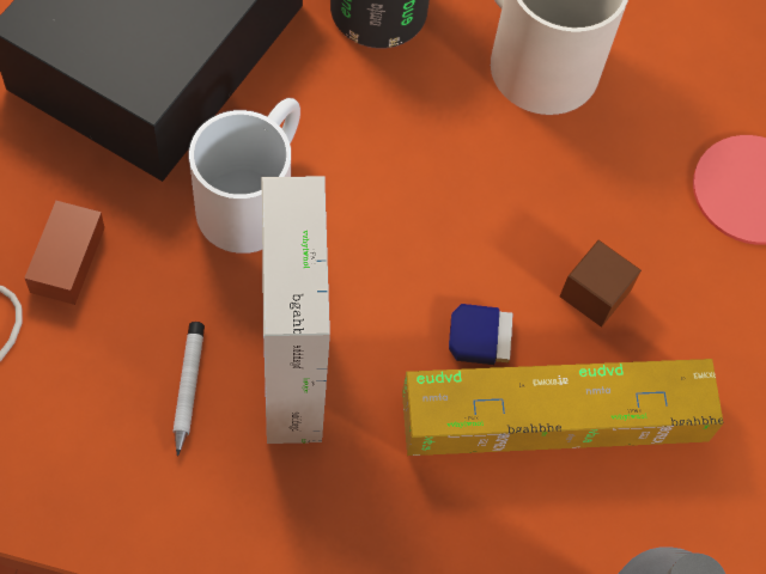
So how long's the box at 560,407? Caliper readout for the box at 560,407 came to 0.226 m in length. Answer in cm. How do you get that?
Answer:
Physical span = 22.6 cm (your figure)
There's nothing to calculate: the length is 22.6 cm.
